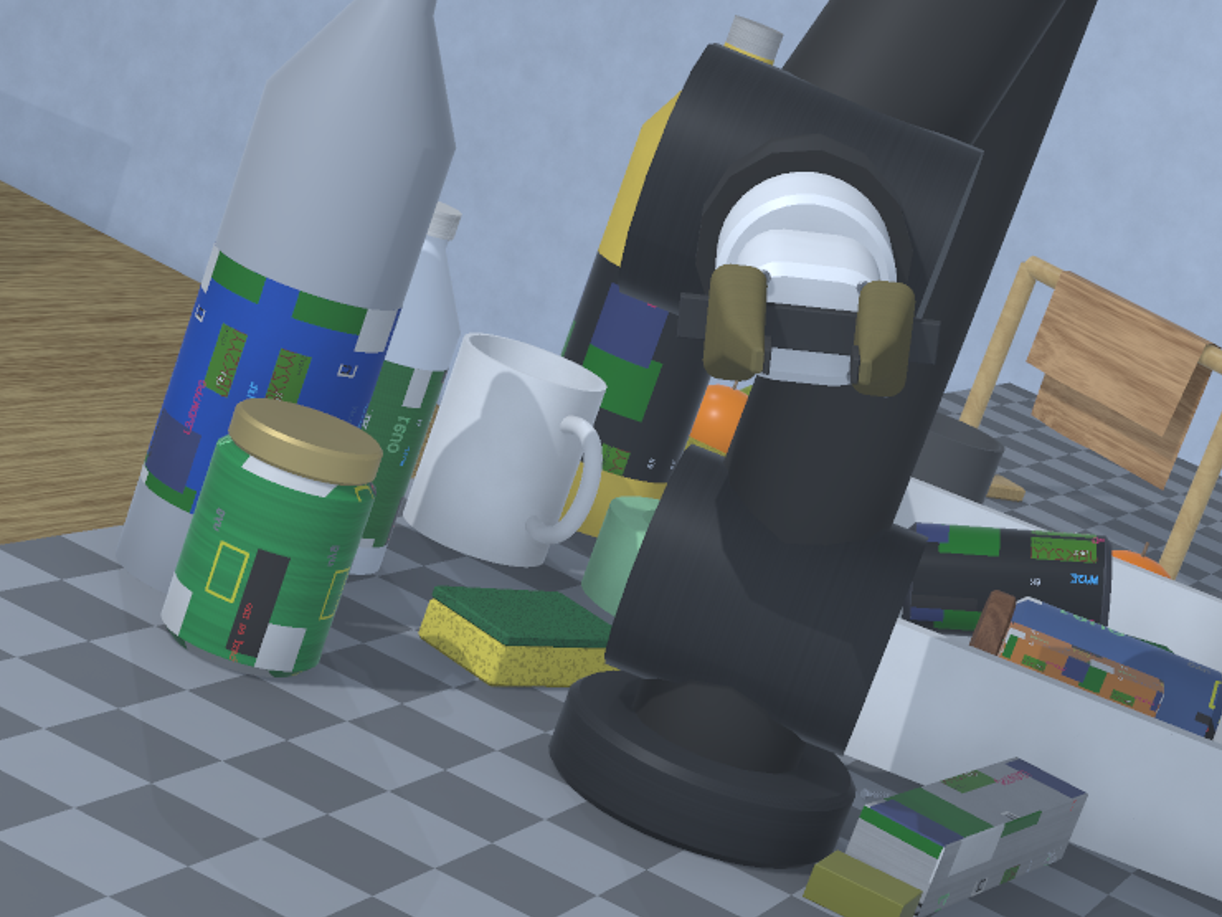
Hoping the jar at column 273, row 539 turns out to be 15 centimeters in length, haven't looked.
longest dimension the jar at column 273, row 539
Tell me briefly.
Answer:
The span of the jar at column 273, row 539 along its longest direction is 12 centimeters.
